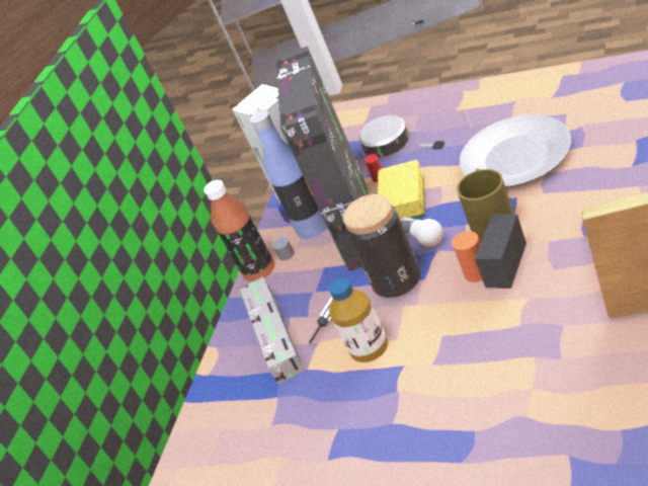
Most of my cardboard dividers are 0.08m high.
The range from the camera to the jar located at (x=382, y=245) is 1.38m.
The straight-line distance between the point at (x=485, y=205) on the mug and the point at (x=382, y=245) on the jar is 0.16m.
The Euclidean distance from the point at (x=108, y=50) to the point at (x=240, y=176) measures 1.31m.
